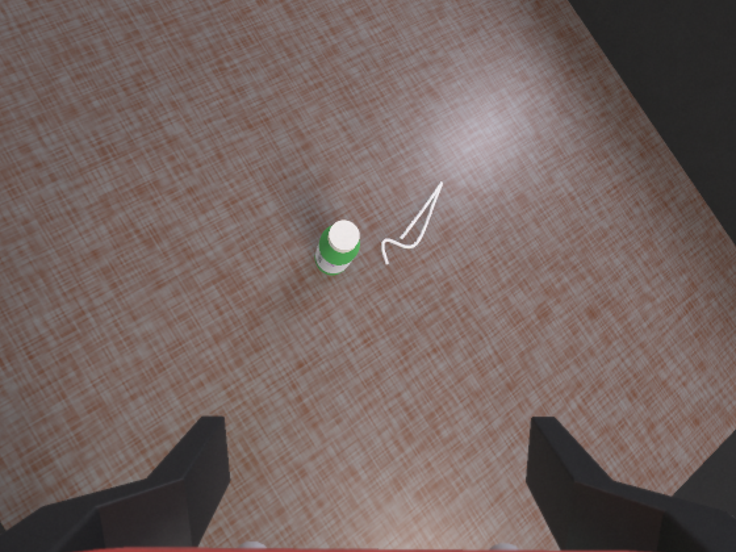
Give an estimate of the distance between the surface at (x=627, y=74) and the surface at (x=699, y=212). 24.8 cm.
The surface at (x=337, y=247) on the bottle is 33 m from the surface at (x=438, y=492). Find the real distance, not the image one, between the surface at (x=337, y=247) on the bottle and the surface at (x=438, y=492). About 32.6 cm, going by the photo. Is 33 m a typo?
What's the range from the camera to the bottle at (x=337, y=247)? 38.4 cm.
